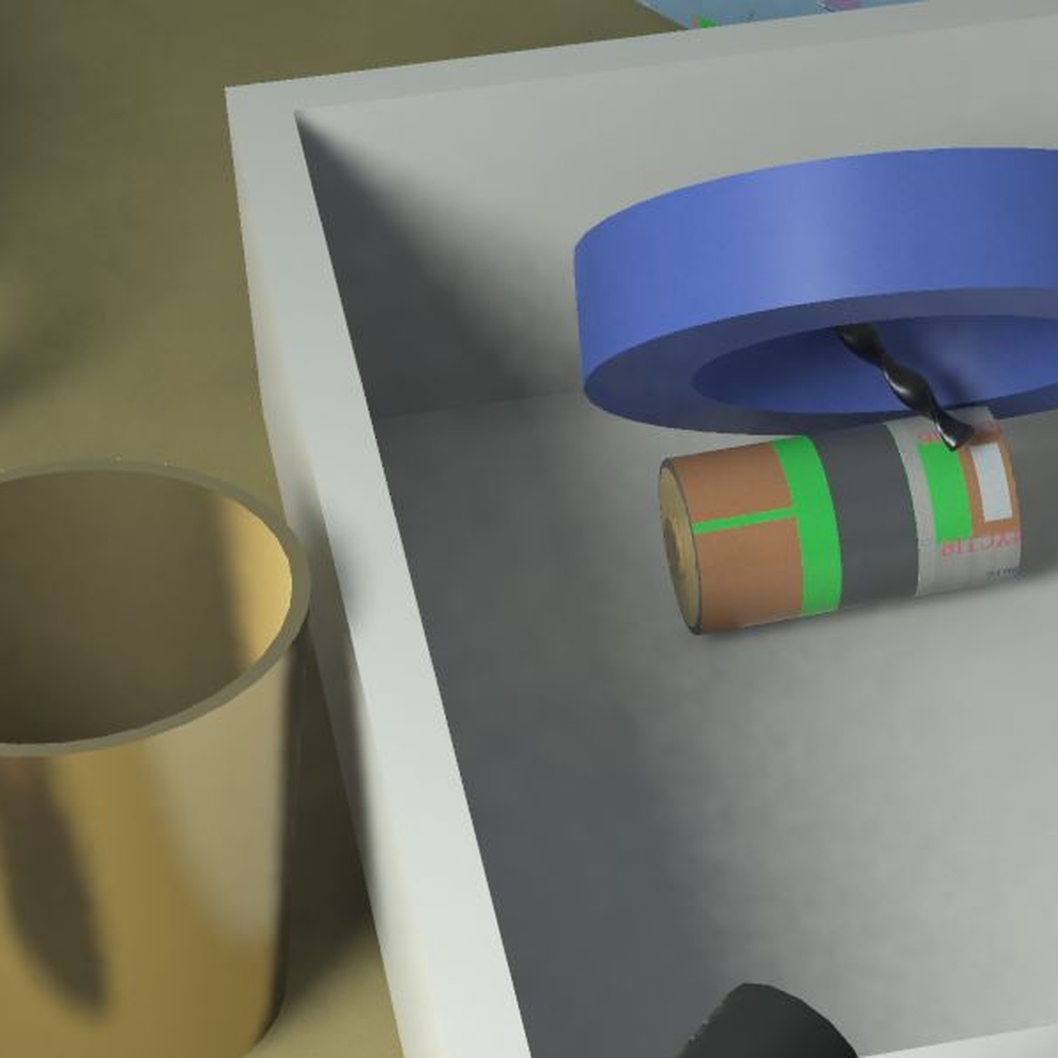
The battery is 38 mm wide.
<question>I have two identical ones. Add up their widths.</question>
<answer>76 mm</answer>
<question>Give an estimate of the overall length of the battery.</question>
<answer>77 mm</answer>
